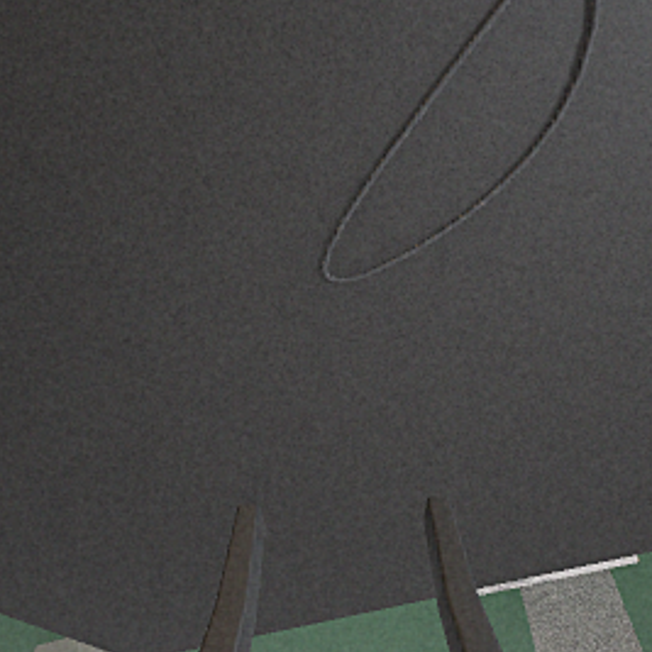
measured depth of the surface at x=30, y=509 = 56 cm
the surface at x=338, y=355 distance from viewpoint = 40 cm
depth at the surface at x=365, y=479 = 50 cm
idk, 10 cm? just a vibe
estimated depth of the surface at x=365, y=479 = 50 cm
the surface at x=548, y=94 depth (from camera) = 28 cm
